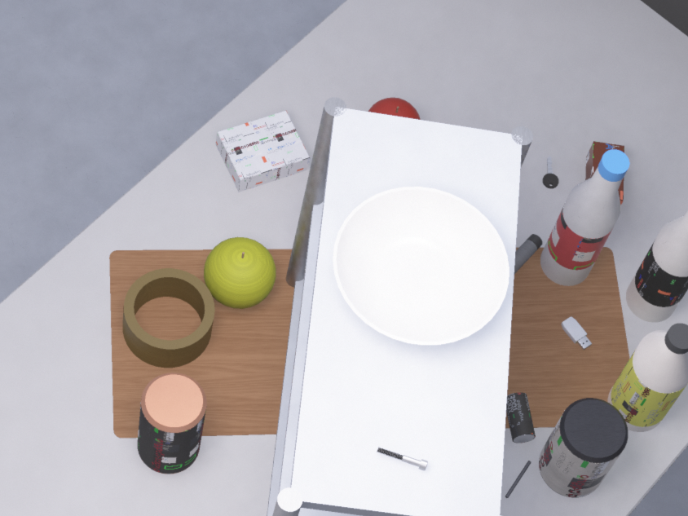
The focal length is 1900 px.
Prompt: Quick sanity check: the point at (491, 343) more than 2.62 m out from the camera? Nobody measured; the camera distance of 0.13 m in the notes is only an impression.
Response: no

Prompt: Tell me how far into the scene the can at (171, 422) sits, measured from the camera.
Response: 1.91 m

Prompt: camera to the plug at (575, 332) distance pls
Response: 2.15 m

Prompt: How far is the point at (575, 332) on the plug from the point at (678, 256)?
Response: 0.17 m

